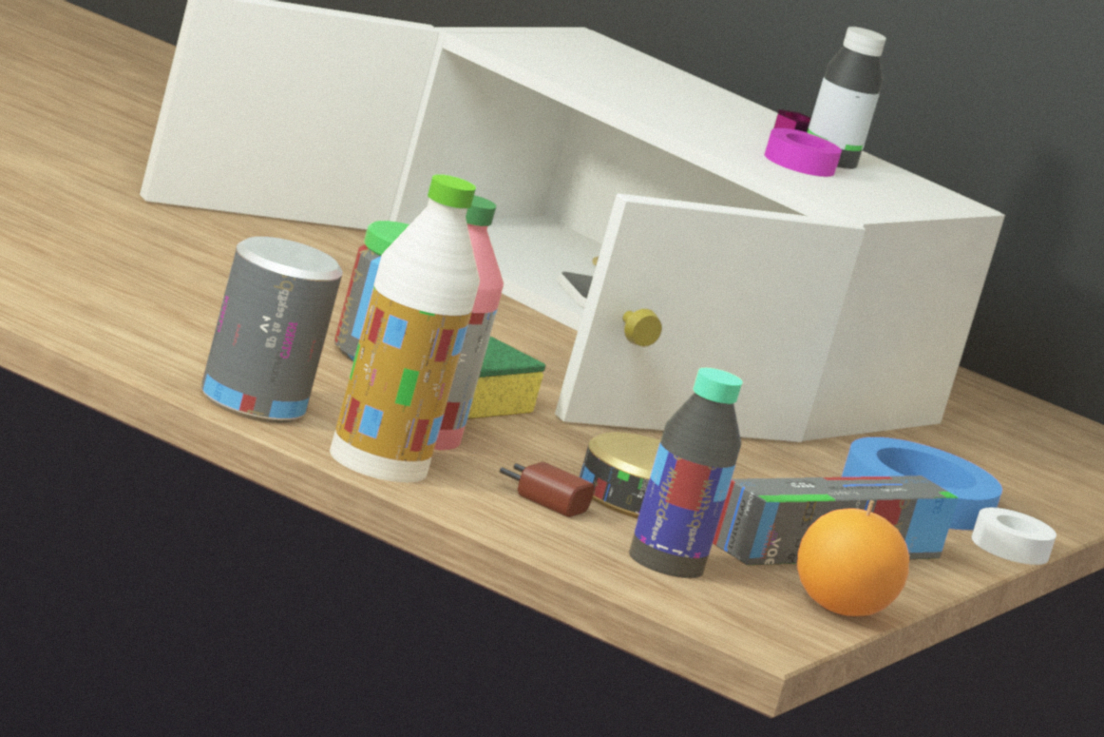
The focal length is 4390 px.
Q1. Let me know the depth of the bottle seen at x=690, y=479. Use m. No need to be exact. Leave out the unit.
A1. 2.9

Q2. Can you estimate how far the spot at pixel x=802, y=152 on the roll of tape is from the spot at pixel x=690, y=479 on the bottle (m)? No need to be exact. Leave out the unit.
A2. 0.5

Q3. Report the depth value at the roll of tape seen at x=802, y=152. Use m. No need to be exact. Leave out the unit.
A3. 3.3

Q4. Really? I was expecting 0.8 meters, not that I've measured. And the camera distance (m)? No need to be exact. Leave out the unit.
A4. 3.3

